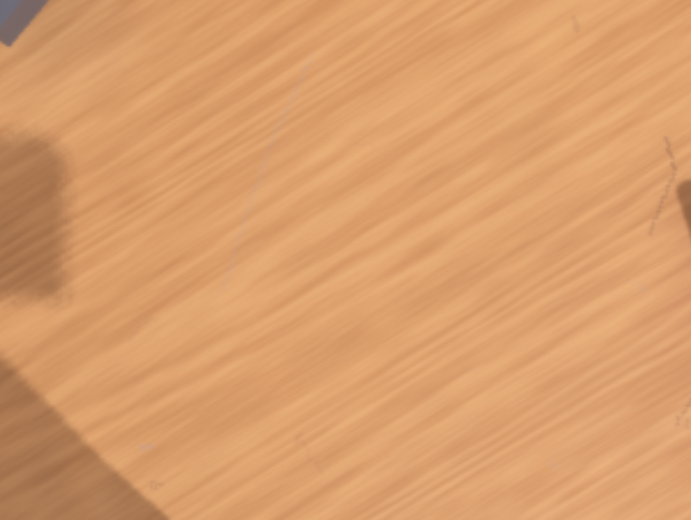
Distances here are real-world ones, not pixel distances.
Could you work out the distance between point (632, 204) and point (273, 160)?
roughly 5.4 centimeters
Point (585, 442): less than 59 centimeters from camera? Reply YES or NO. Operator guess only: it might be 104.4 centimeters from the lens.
YES
